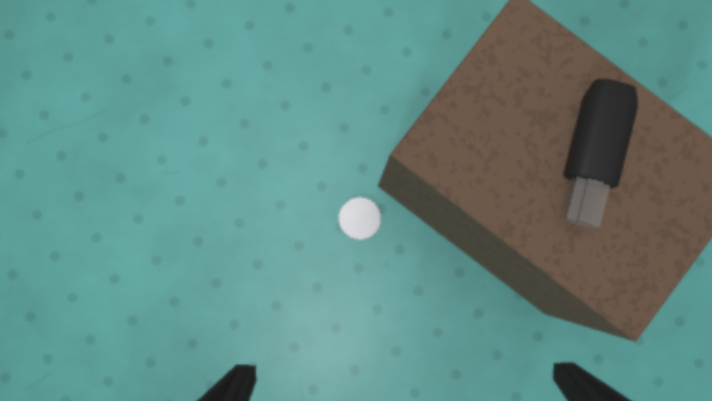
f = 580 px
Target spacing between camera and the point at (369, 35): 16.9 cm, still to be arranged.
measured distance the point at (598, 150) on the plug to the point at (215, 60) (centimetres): 20.2
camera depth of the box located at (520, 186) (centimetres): 20.7
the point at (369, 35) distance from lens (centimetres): 31.2
